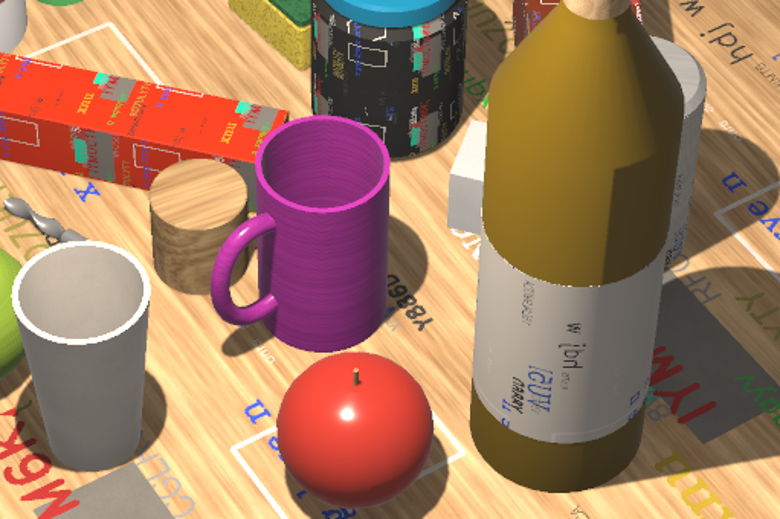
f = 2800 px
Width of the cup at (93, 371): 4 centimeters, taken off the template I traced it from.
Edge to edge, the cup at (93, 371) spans 4 centimeters.
